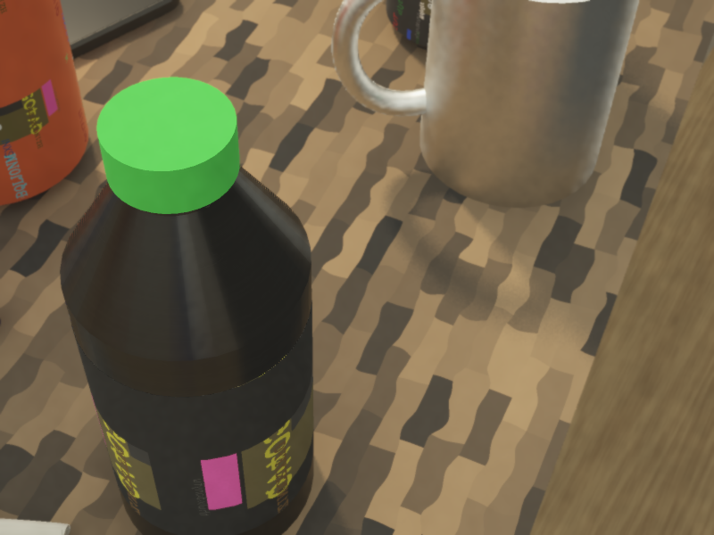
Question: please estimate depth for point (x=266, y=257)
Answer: 25.8 centimeters.

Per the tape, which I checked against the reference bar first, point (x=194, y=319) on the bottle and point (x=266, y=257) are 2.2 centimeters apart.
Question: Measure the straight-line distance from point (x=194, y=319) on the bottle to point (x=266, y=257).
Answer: 2.2 centimeters.

